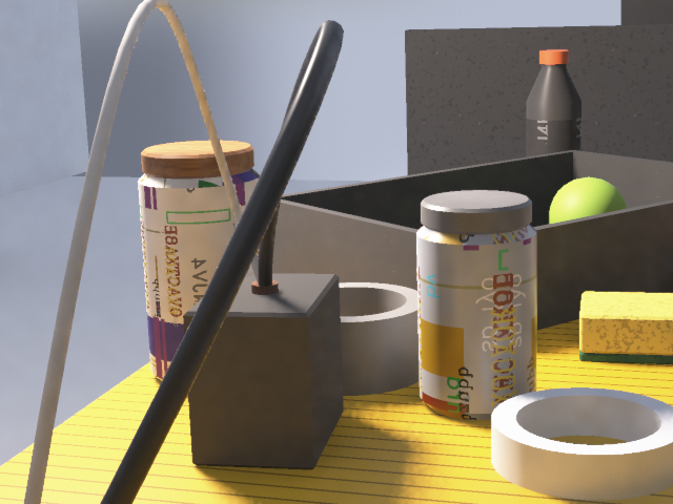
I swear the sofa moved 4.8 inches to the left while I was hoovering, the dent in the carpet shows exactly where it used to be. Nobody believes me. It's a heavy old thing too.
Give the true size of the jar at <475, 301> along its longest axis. 5.4 inches.
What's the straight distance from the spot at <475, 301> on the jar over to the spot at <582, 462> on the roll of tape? 5.1 inches.
